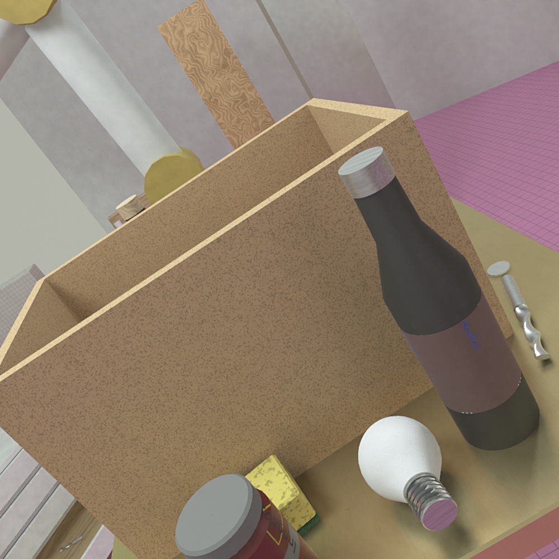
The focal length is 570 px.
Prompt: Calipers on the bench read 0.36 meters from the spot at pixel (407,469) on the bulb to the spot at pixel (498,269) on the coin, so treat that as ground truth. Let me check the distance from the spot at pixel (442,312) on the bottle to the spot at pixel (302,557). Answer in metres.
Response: Straight line: 0.234 meters.

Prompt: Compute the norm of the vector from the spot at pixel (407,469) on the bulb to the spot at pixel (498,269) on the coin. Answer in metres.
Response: 0.36 meters

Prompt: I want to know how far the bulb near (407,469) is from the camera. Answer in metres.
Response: That's 0.49 meters.

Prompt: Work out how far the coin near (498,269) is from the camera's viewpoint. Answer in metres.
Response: Depth: 0.748 meters.

